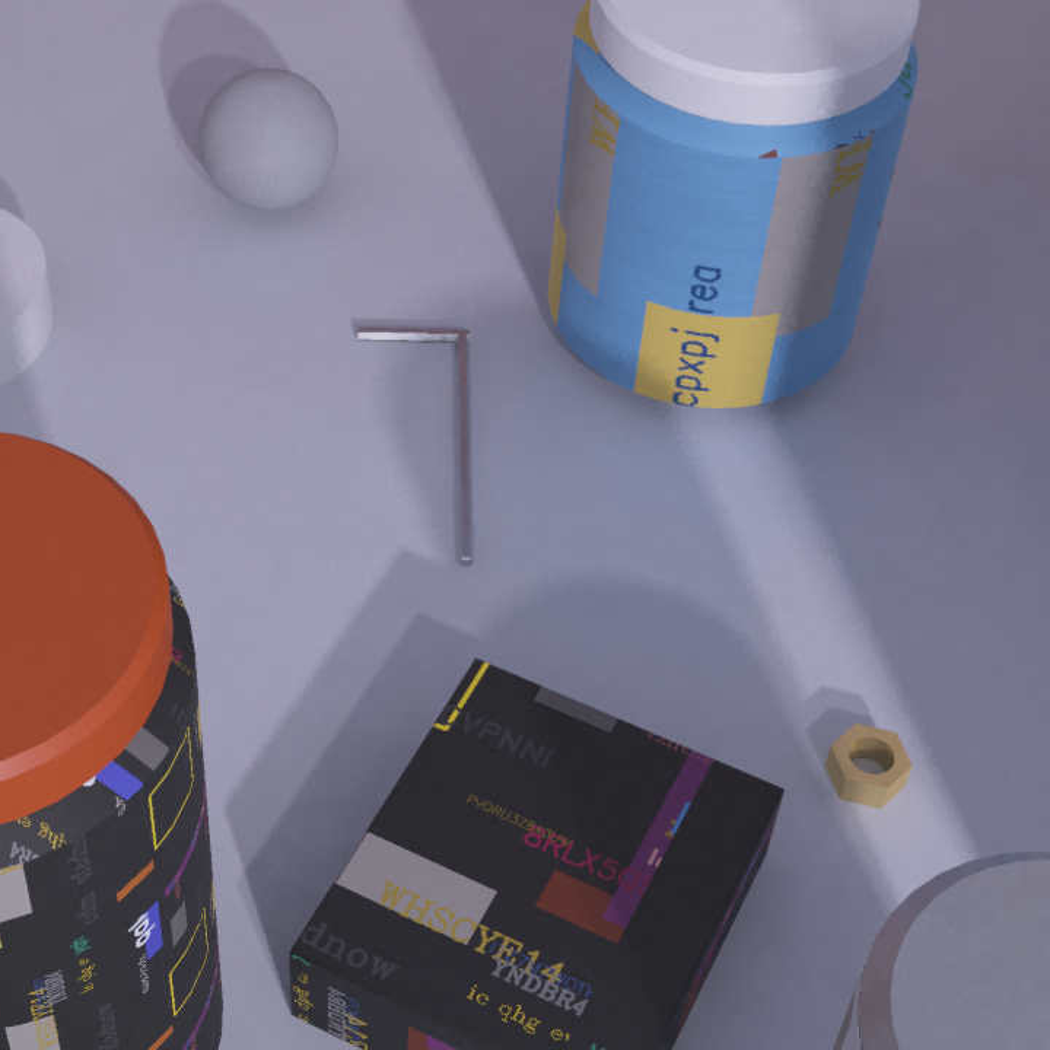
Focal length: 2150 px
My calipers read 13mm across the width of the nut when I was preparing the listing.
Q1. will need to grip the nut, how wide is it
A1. 13mm

